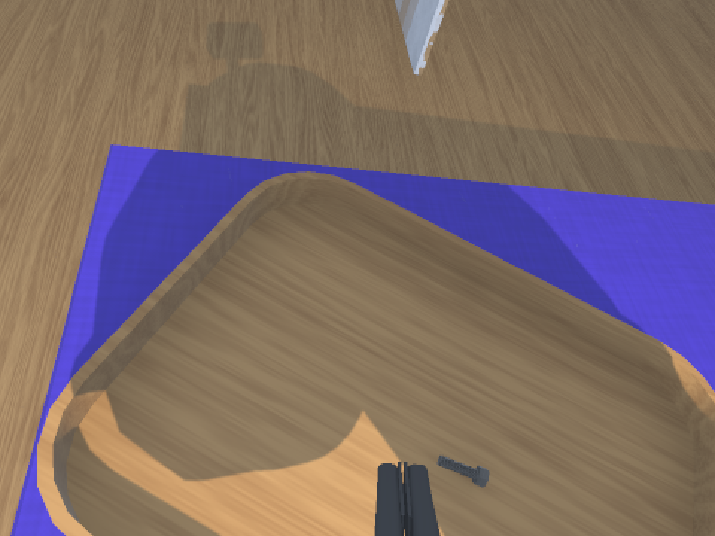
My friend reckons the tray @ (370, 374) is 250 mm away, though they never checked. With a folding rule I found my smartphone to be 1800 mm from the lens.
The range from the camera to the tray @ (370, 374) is 255 mm.
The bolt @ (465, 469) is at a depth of 231 mm.
